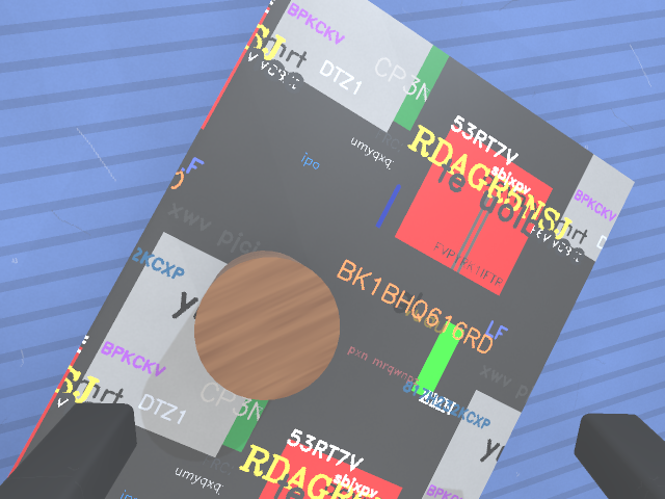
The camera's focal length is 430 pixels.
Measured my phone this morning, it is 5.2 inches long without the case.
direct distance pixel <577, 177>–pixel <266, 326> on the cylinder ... 4.6 inches
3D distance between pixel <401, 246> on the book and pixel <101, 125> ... 3.9 inches
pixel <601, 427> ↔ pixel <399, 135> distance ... 3.6 inches
